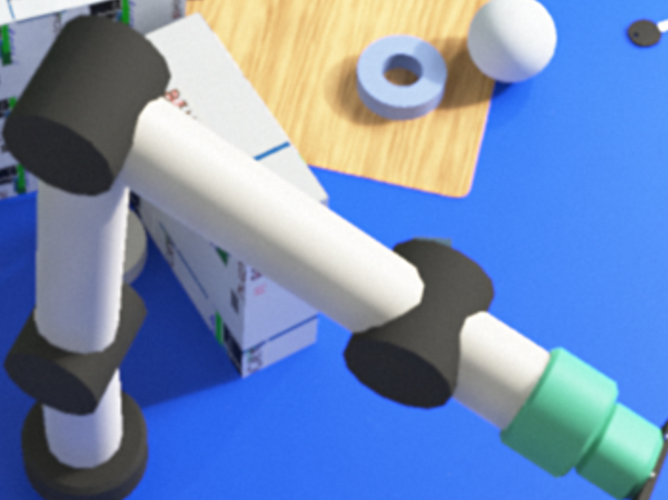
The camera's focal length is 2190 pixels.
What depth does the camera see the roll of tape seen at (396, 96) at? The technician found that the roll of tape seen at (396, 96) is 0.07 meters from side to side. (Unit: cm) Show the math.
True size ~ 7.0 cm (given)
Edges: (357, 77), (445, 77)
Apparent size = 445 - 357 = 88 px
Depth = focal length * true size / apparent size = 2190 * 7.0 / 88 = 174.2 cm
